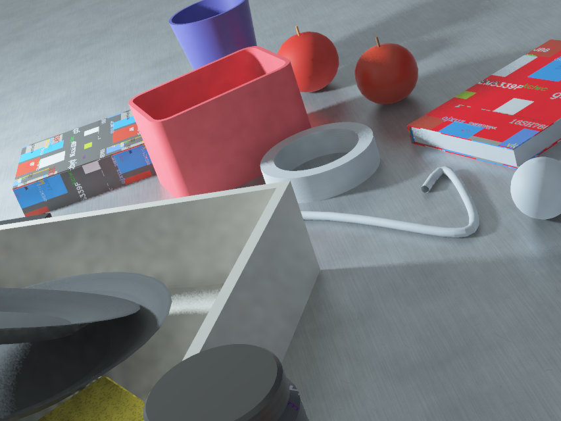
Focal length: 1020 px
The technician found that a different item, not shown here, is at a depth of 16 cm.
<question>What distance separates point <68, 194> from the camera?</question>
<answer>99.6 cm</answer>
